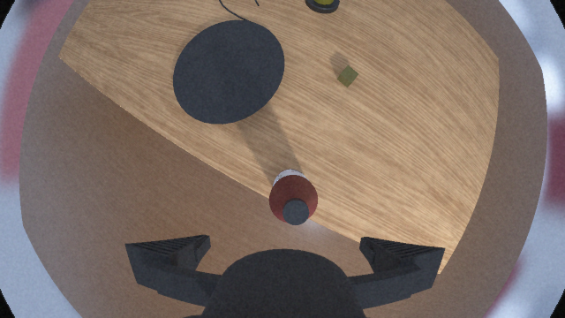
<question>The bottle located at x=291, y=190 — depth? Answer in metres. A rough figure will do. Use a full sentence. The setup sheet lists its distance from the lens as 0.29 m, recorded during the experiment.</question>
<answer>The depth of the bottle located at x=291, y=190 is 0.29 m.</answer>
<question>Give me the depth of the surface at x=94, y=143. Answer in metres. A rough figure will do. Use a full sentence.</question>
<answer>The surface at x=94, y=143 has a depth from the camera of 1.32 m.</answer>
